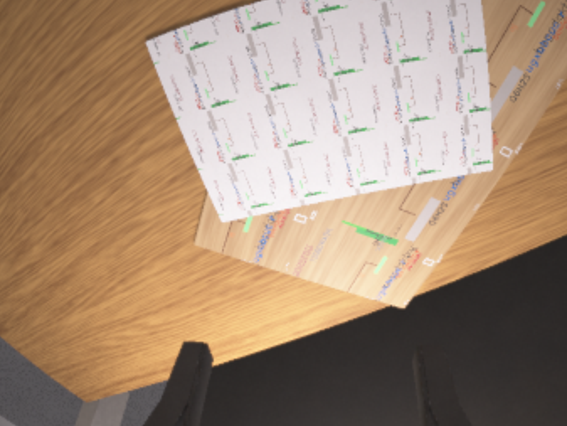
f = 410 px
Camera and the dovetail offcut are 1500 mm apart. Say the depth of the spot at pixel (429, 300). That's 773 mm.
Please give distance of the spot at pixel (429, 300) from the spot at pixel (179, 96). I'd say 625 mm.
